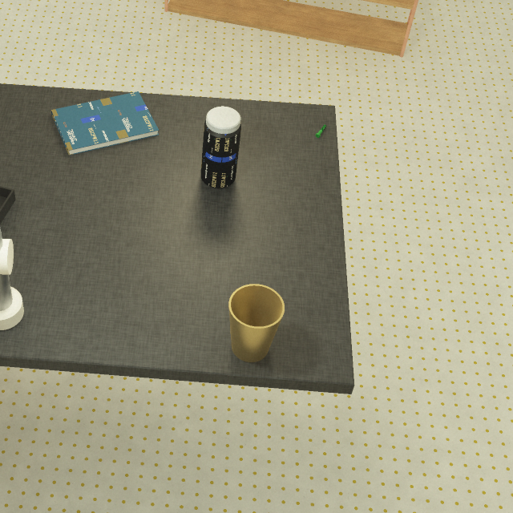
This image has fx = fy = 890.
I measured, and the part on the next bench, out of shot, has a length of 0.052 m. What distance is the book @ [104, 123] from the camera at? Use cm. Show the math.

True size ≈ 18.3 cm
Endpoints: (59, 132), (149, 112)
Apparent size = √((149 - 59)² + (132 - 112)²) = 92 px
Depth = focal length × true size / apparent size = 890 × 18.3 / 92 = 177.0 cm
